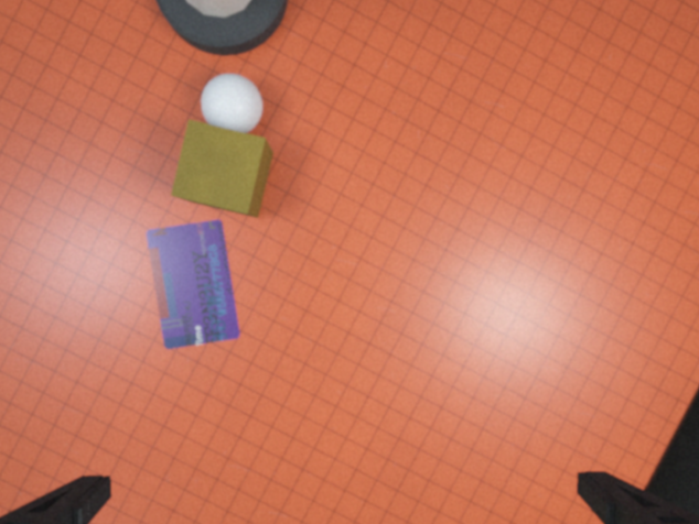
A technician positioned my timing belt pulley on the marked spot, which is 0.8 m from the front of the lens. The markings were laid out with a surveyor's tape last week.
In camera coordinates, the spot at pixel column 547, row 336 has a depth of 0.38 m.
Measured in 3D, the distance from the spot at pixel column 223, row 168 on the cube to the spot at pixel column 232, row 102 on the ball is 0.04 m.
